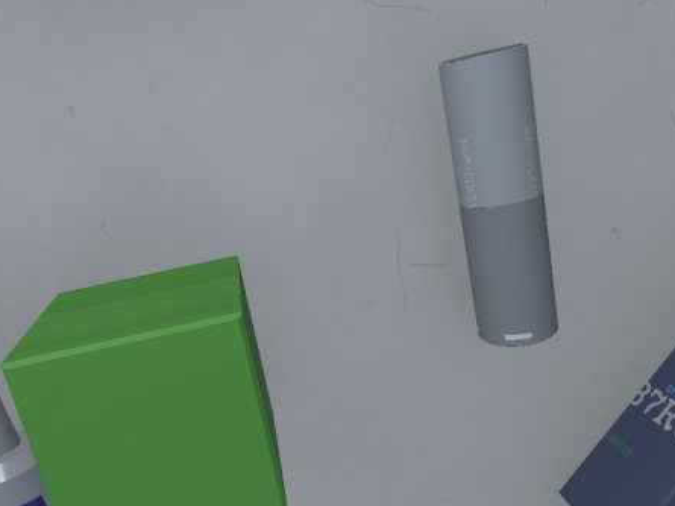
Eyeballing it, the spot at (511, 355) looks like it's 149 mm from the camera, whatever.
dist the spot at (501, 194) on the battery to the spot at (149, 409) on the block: 84 mm.
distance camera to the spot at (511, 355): 172 mm.
